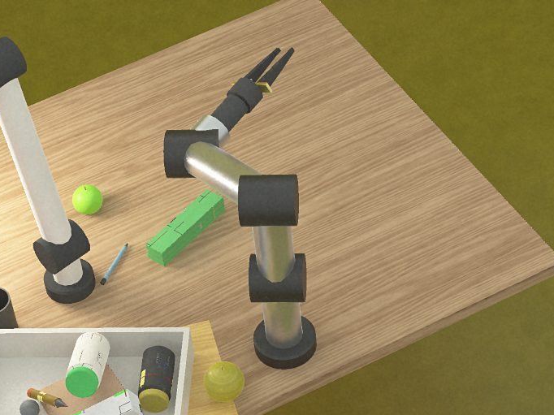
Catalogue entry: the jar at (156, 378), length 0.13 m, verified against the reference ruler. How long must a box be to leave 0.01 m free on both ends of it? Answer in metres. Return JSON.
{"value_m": 0.15}

